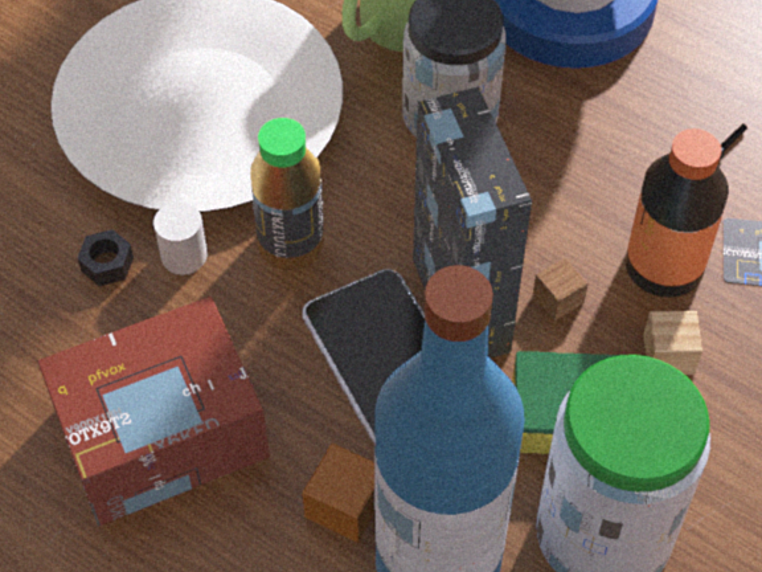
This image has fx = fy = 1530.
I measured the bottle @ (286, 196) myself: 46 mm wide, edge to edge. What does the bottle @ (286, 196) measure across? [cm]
4.6cm.
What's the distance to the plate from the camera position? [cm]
Roughly 119.4cm.
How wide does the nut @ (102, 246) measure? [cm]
Roughly 3.7cm.
